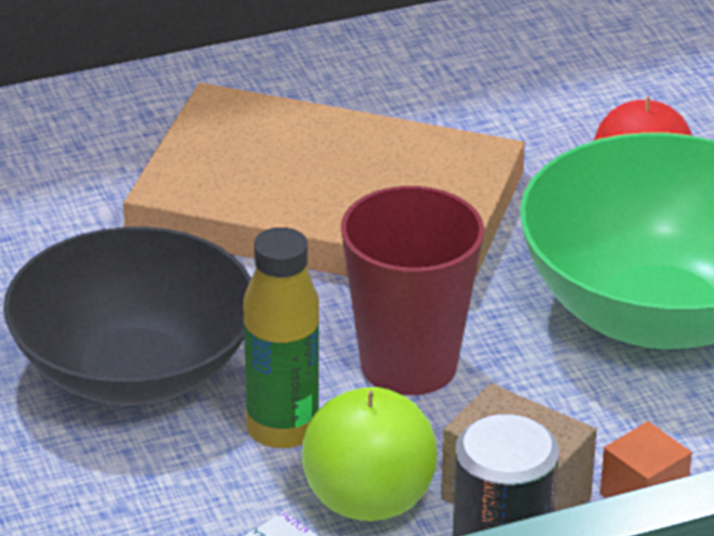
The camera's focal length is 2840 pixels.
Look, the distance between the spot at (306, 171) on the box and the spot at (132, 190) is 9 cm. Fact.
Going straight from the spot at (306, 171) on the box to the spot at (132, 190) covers 9 cm.
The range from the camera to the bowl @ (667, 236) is 145 cm.
